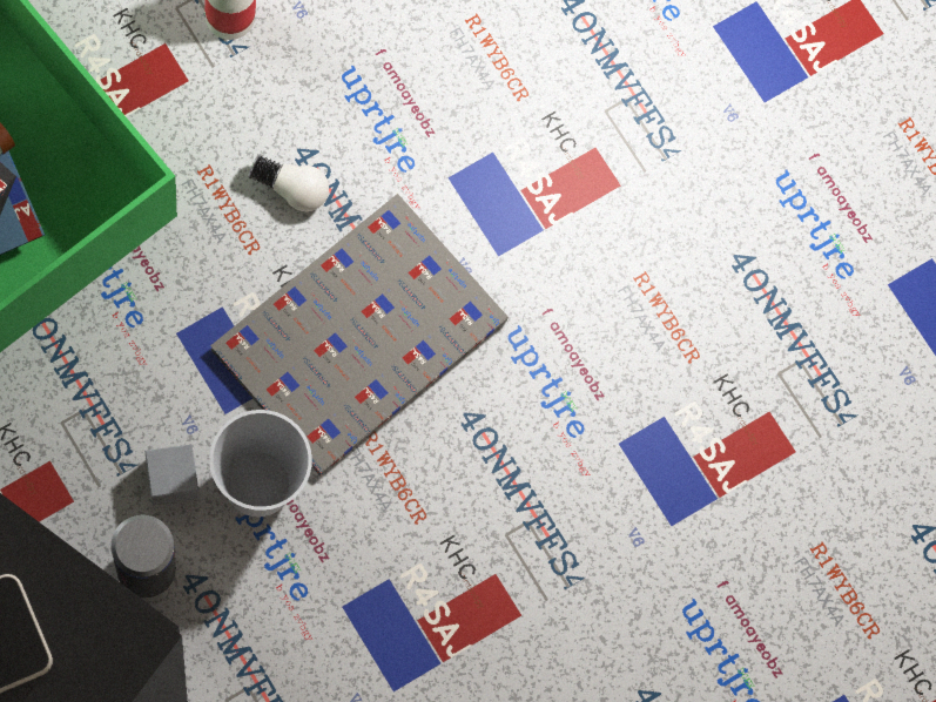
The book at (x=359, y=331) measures 0.15 metres across.
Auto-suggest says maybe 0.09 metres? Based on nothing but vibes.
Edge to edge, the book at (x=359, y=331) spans 0.15 metres.
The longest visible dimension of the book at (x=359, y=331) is 0.22 metres.
